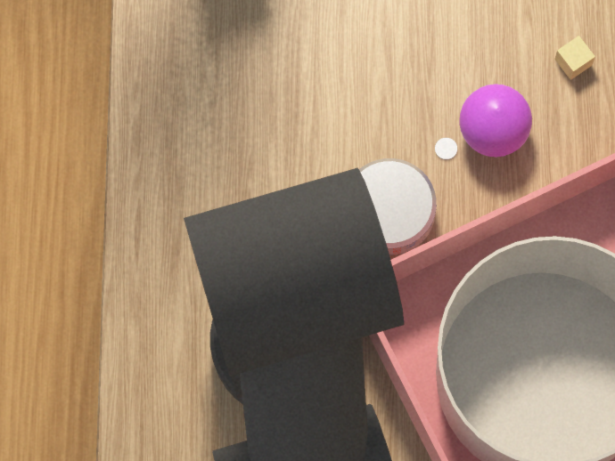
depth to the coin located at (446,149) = 1.9 m
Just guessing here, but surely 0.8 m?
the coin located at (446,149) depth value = 1.9 m
